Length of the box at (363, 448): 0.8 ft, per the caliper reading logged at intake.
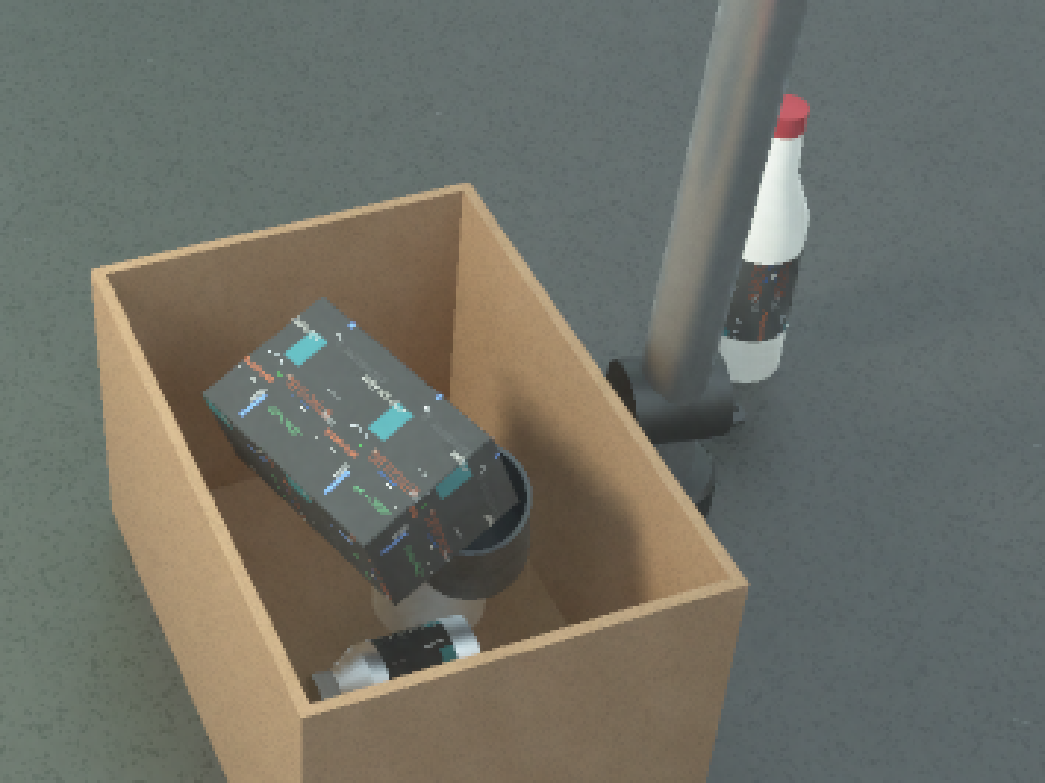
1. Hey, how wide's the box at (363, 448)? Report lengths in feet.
0.5
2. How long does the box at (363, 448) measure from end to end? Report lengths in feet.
0.8
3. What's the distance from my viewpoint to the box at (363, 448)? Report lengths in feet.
5.5
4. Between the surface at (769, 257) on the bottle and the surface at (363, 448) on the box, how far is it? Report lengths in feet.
1.9
